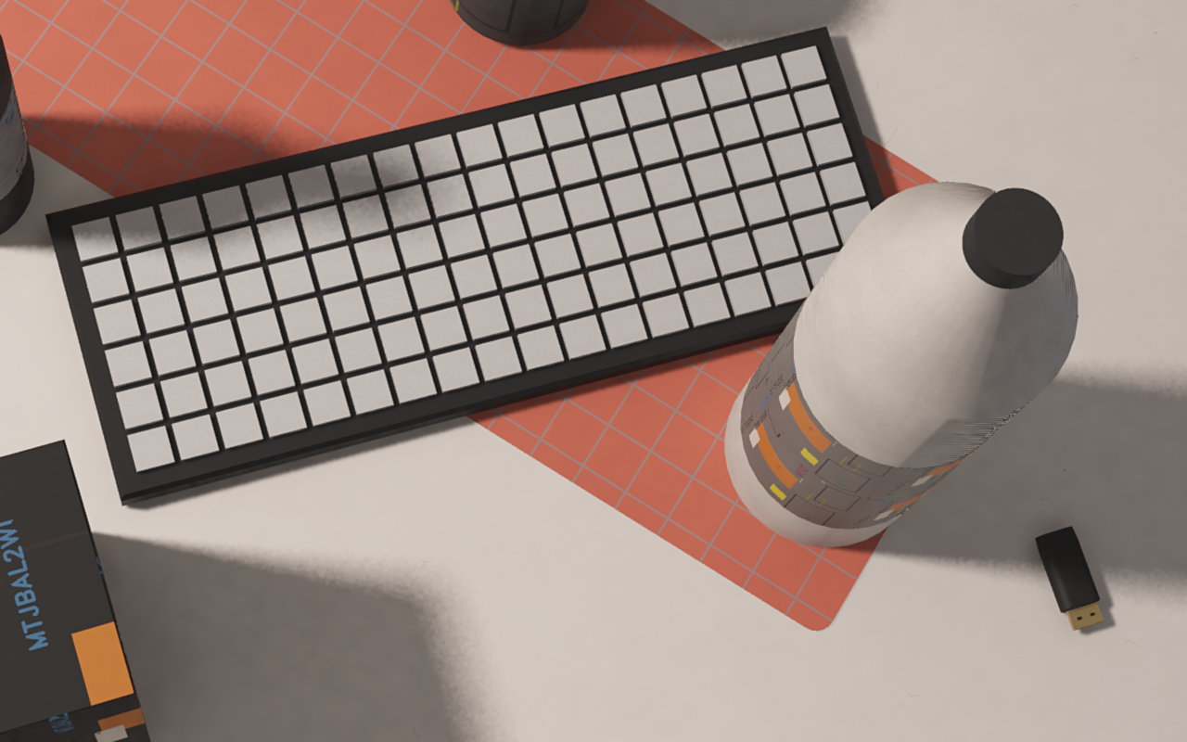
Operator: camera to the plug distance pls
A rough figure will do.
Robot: 116 cm
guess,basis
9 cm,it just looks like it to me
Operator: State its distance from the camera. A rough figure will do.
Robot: 116 cm
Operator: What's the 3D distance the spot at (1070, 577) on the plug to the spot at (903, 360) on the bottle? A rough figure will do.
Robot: 27 cm
